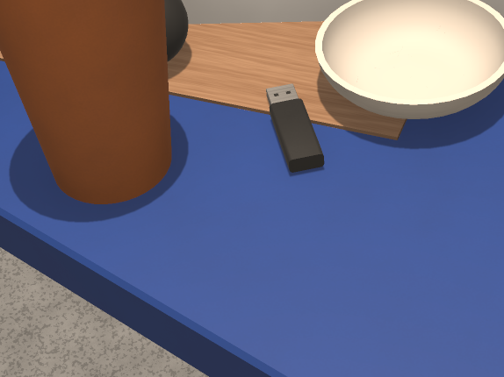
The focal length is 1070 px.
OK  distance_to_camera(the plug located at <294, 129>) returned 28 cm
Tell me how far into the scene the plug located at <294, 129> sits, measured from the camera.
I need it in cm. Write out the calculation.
Depth = 28.0 cm (from the question)
Answer: 28.0 cm
